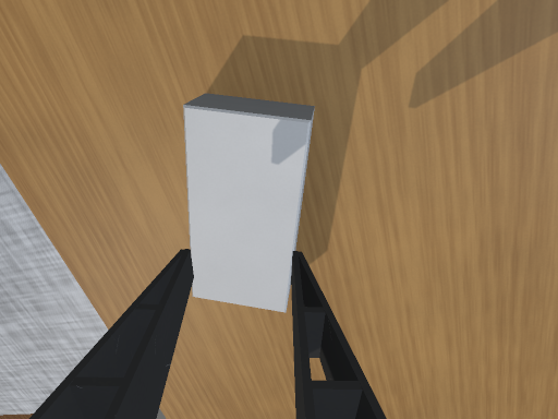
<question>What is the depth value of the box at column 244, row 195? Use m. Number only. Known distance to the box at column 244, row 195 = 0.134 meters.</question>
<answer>0.134</answer>
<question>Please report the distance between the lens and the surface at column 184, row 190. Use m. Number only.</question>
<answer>0.166</answer>
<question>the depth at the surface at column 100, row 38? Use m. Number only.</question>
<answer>0.139</answer>
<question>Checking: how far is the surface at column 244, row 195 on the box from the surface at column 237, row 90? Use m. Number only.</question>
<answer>0.044</answer>
